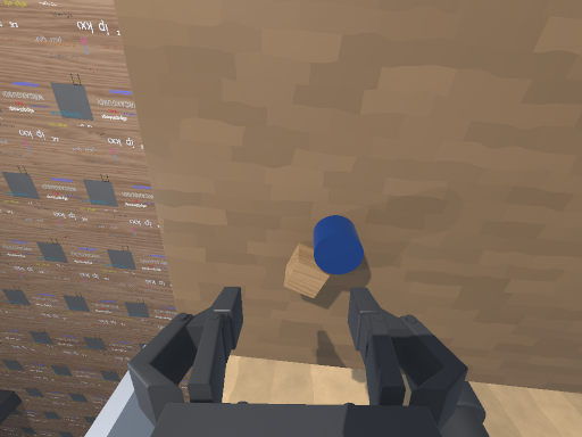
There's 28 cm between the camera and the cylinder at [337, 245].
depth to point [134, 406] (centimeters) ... 165
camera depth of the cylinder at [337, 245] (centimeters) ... 28
